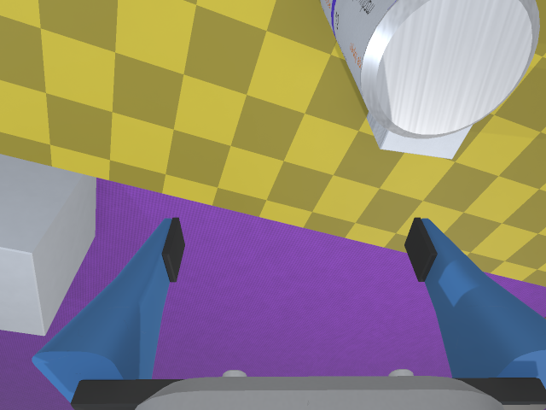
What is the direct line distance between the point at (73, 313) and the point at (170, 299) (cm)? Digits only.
62
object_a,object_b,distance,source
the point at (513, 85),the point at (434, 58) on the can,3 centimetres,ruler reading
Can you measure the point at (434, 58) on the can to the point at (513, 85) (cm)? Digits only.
3
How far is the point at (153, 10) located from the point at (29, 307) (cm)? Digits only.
133
